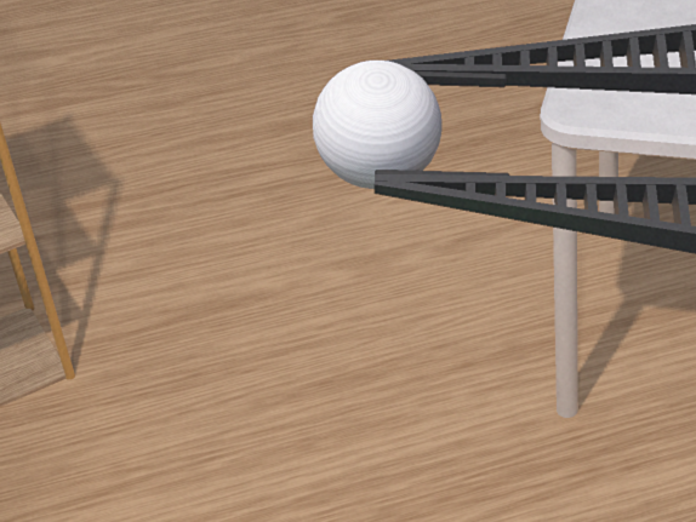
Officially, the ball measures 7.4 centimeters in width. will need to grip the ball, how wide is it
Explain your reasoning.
True size = 7.4 cm, as given
There's nothing to calculate: the width is 7.4 cm.
